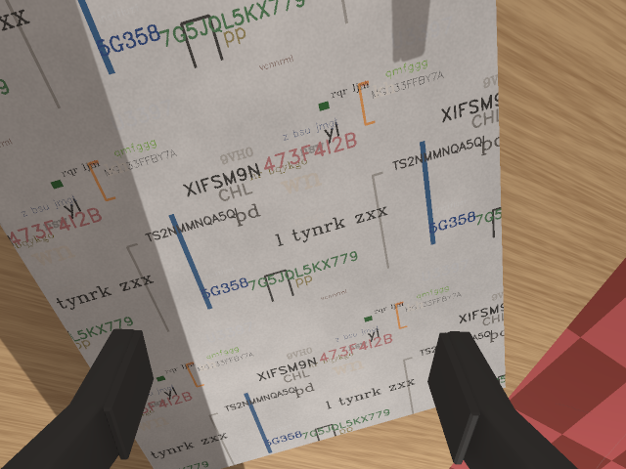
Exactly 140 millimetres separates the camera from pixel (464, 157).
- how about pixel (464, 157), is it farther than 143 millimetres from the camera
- No
